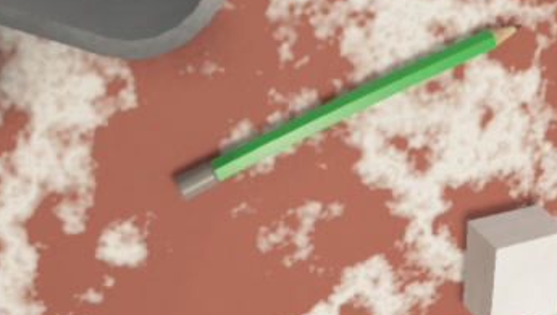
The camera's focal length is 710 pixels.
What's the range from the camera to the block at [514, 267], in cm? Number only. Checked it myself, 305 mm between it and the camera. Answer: 30.5
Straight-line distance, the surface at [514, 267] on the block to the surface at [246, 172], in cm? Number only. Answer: 12.9
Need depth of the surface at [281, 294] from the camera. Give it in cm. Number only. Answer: 31
